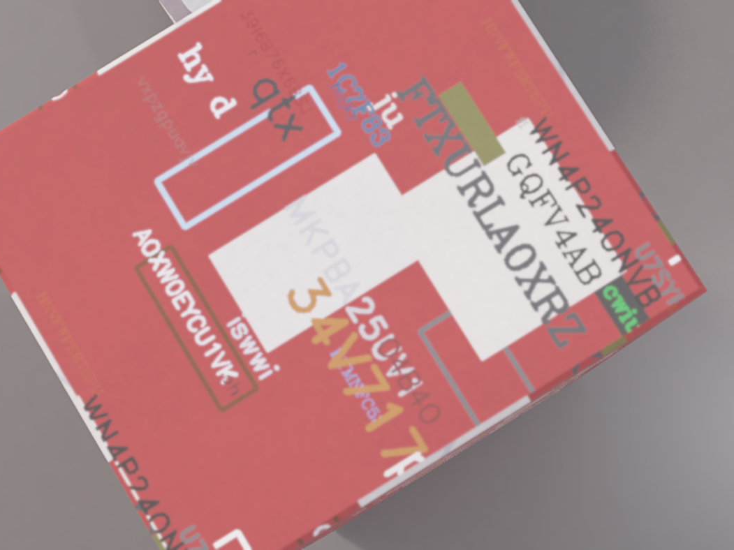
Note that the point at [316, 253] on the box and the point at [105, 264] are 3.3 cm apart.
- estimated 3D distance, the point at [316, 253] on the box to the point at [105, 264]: 3.3 cm.
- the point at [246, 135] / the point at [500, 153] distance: 4 cm.
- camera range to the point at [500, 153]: 23.2 cm.
